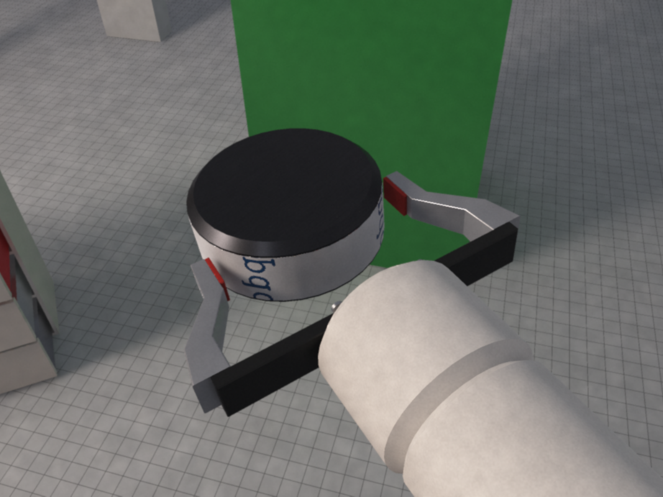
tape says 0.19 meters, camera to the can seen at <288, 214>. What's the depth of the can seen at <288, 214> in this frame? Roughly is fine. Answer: 0.19 meters
